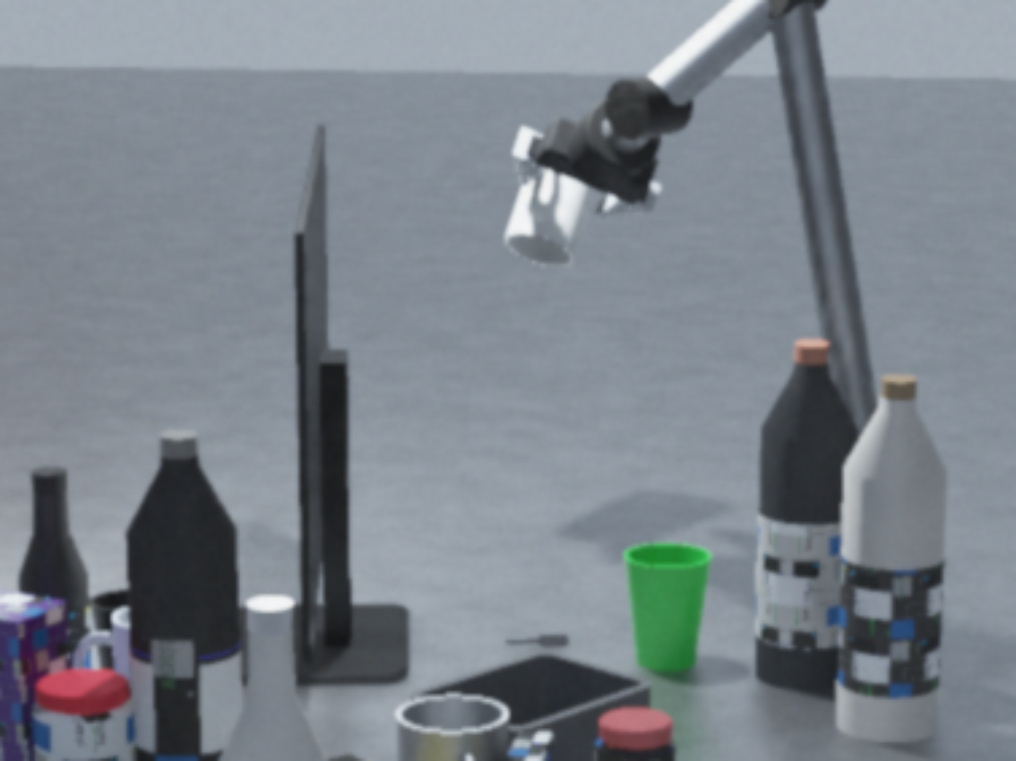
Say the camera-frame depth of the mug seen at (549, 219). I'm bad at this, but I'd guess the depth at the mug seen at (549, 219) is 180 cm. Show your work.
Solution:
Actual span ≈ 6.7 cm
Opposite edges: (518, 208), (582, 229)
Span in the image = √((582 - 518)² + (229 - 208)²) = 67 px
Focal length ≈ 3100 px
Distance from the camera = focal length · actual span / span in the image = 3100 · 6.7 / 67 = 310.0 cm
